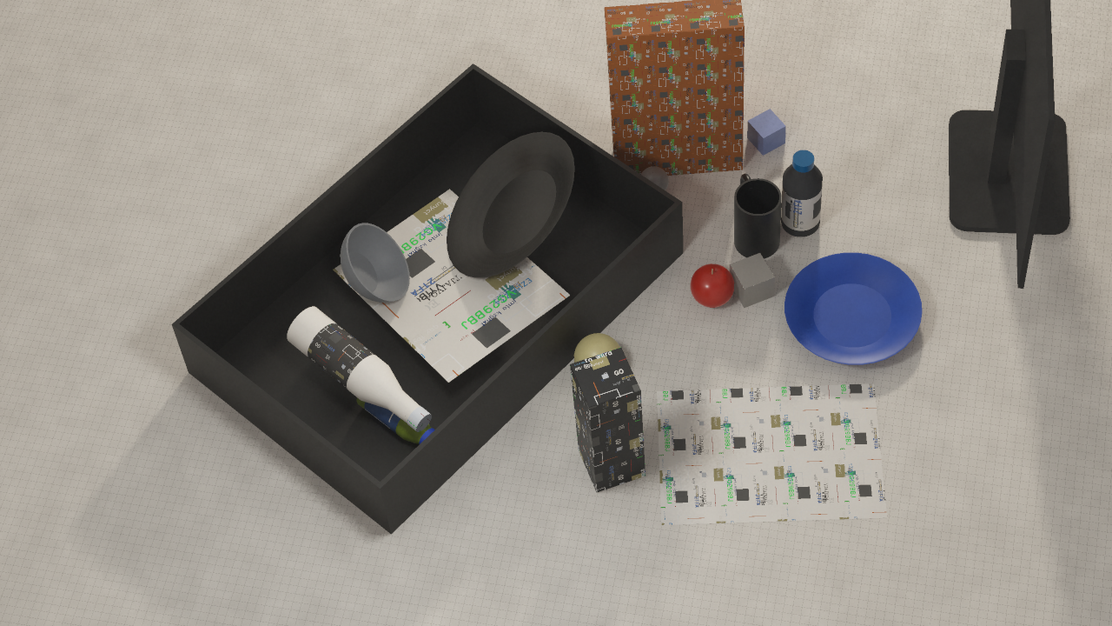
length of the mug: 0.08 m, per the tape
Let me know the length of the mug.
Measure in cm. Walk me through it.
Actual size = 8.0 cm (from the question)
There's nothing to calculate: the length is 8.0 cm.
